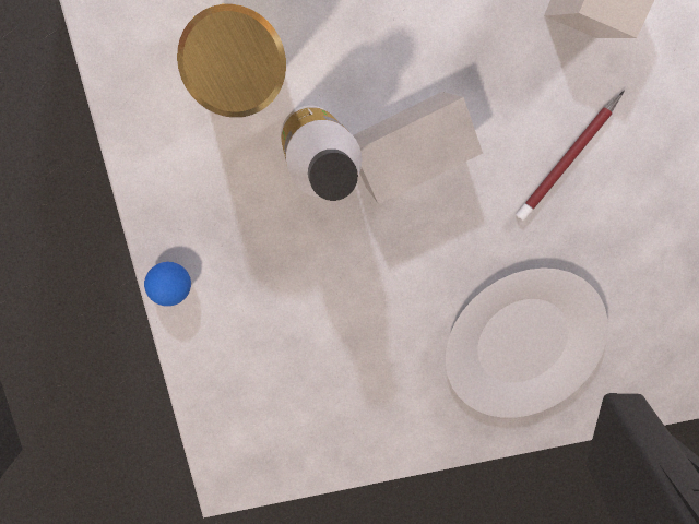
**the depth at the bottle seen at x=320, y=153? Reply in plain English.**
I'd say 33.5 centimeters.

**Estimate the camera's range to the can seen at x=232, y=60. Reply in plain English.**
Maybe 33.2 centimeters.

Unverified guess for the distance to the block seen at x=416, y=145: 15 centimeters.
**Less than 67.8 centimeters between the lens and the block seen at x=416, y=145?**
Yep

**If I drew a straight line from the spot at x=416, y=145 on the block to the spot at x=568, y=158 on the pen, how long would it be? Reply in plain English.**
Approximately 16.9 centimeters.

